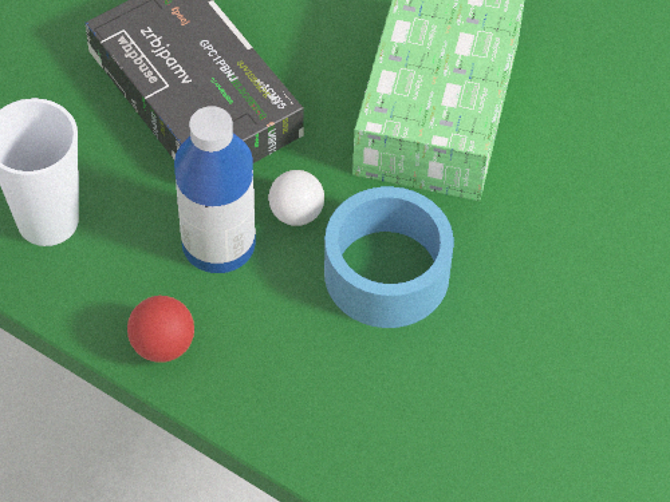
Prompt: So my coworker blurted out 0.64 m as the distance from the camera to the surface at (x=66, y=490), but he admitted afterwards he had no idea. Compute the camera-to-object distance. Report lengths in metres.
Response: It's about 2.3 m away.

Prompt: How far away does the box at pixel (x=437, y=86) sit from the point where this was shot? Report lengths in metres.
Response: The depth is 1.48 m.

